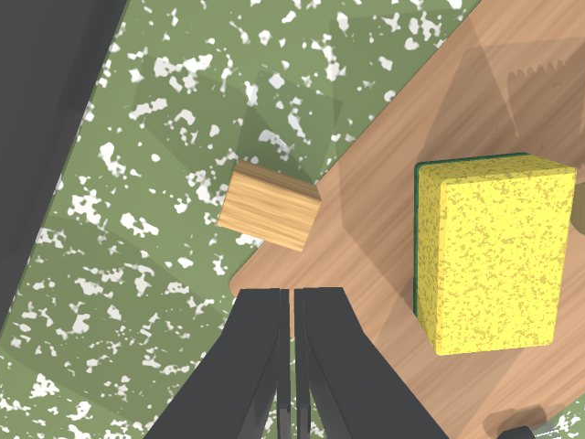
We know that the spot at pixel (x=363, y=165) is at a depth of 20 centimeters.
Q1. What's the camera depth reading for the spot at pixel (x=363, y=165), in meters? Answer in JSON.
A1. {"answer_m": 0.2}

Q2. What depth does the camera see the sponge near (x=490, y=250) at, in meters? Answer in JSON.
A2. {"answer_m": 0.175}

